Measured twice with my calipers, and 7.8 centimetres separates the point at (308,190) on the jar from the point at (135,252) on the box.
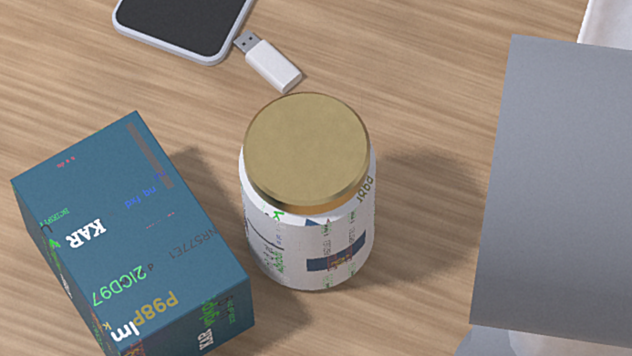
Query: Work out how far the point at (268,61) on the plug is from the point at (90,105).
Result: 8.1 centimetres
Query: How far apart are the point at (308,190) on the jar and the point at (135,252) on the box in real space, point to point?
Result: The answer is 7.8 centimetres.
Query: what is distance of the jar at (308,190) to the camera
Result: The camera is 80.1 centimetres from the jar at (308,190).
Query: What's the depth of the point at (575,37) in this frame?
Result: The depth is 92.6 centimetres.
